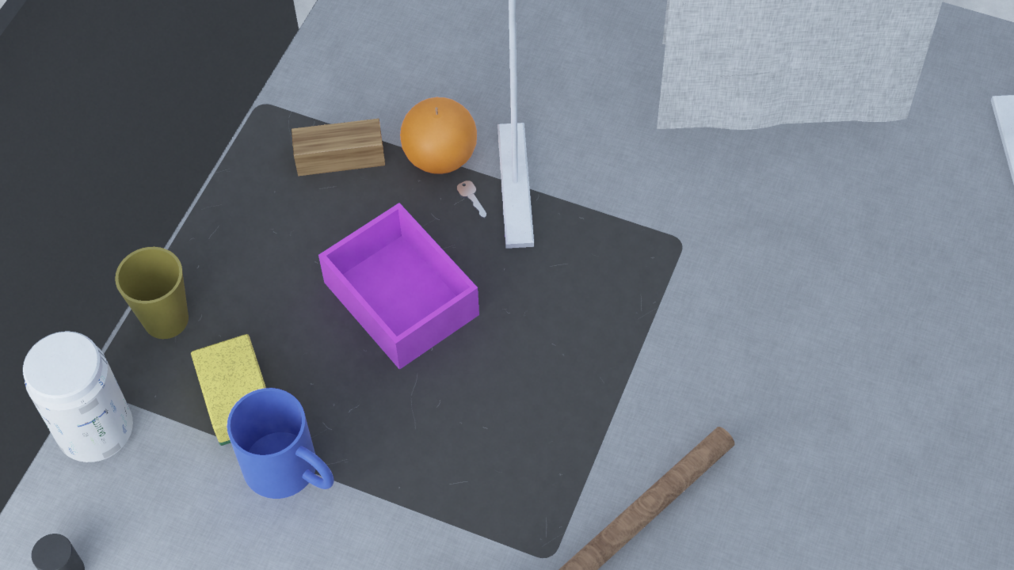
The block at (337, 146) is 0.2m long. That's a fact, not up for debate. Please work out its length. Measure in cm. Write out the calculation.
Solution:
True size ≈ 20.0 cm, as given
Answer: 20.0 cm
